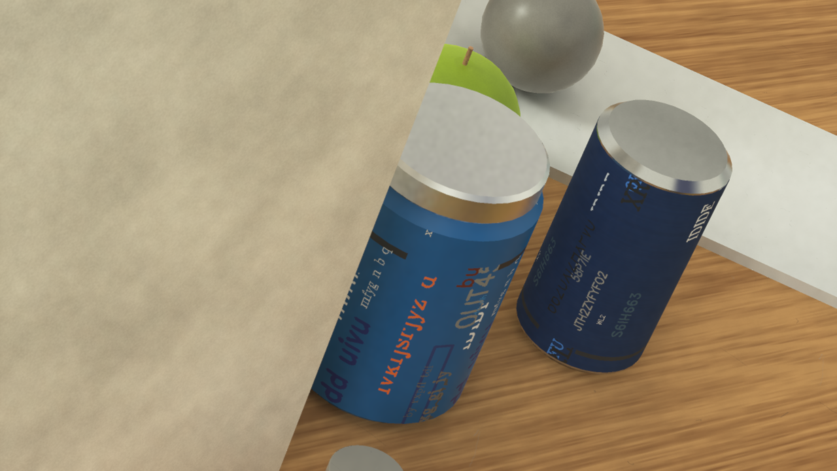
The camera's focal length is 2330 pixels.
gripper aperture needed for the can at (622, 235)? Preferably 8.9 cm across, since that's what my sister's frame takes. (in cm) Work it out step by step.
Depth ≈ 108.2 cm
Edge pixels: (559, 205), (684, 268)
Span in pixels = √((684 - 559)² + (268 - 205)²) = 140 px
Physical span = depth × span in pixels / focal length = 108.2 × 140 / 2330 = 6.5 cm
